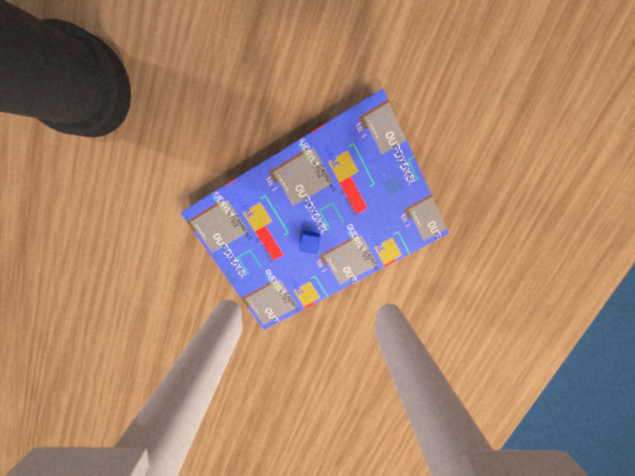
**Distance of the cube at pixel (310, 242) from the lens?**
241 mm

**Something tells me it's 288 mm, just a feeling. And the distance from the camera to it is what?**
241 mm

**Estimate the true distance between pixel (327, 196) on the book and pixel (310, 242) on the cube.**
46 mm

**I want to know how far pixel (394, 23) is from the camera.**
232 mm

